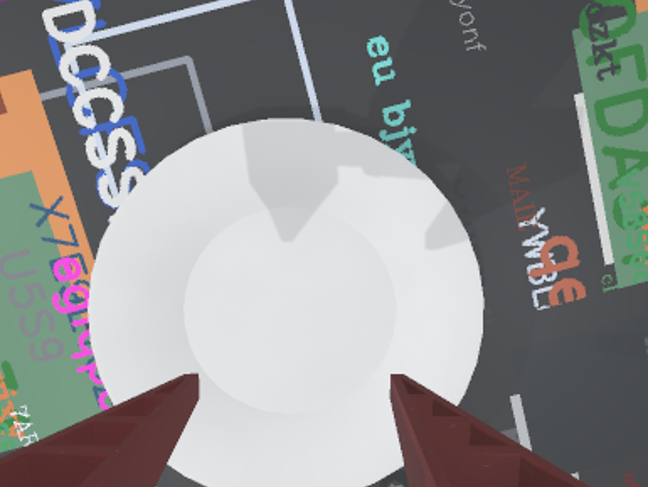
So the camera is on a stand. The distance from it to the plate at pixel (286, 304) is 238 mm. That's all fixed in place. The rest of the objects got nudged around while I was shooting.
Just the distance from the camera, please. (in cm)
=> 23.8
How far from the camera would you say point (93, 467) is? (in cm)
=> 9.6
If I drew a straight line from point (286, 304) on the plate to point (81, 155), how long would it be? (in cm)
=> 12.5
